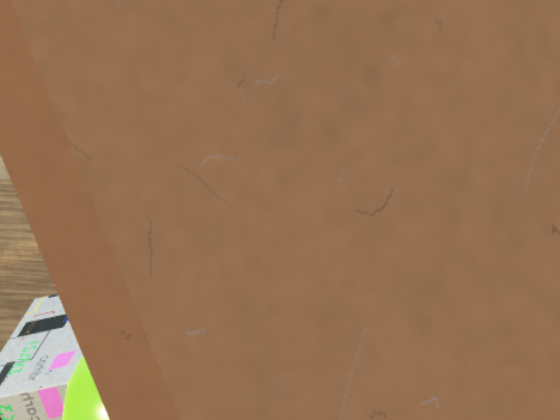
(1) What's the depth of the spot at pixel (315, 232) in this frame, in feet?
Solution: Approximately 4.3 feet.
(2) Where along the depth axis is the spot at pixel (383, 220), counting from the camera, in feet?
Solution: 4.4 feet.
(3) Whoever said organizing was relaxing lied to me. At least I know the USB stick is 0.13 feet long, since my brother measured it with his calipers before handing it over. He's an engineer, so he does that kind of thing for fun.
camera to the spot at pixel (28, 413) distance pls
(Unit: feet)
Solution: Around 6.7 feet.
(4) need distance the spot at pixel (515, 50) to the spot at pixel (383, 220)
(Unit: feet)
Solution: Roughly 0.3 feet.
